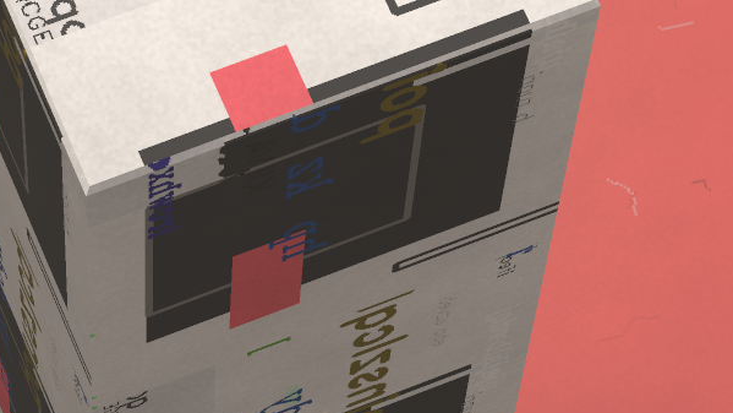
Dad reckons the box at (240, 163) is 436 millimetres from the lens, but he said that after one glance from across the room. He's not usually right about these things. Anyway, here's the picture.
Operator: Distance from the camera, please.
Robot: Roughly 581 millimetres from the viewpoint.
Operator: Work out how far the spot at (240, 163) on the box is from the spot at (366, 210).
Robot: Approximately 36 millimetres.
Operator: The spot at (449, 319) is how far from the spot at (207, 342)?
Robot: roughly 46 millimetres
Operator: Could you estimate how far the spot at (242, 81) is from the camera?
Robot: 577 millimetres.
